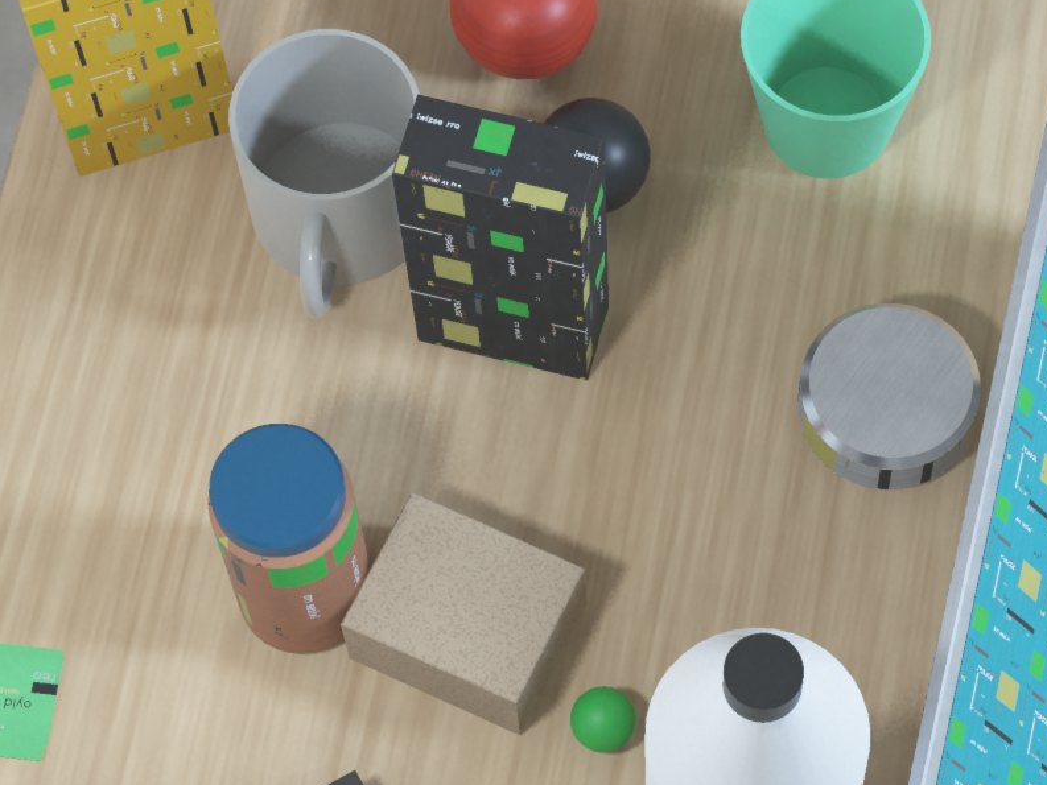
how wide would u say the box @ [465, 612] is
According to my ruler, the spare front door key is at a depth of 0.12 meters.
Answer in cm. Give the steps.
Distance from the camera ≈ 156.8 cm
Edge pixels: (370, 569), (560, 655)
Span in pixels = √((560 − 370)² + (655 − 569)²) = 209 px
Focal length ≈ 3450 px
Actual span = distance from the camera × span in pixels / focal length = 156.8 × 209 / 3450 = 9.5 cm
